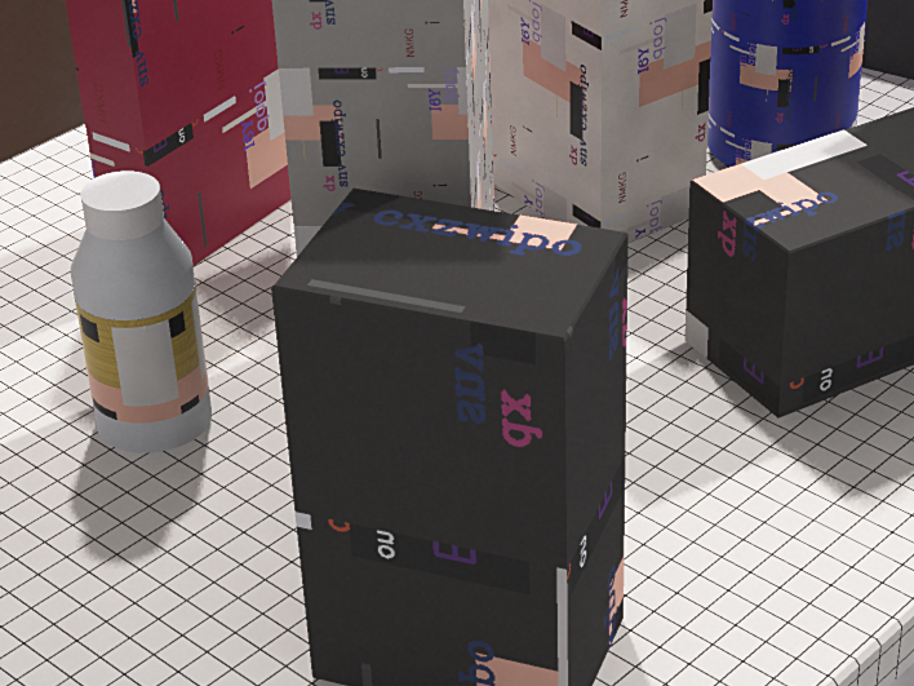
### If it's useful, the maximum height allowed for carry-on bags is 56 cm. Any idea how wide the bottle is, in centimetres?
Roughly 4.6 cm.

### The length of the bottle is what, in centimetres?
It measures roughly 11.5 cm.

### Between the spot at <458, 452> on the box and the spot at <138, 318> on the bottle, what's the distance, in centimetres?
About 20.6 cm.

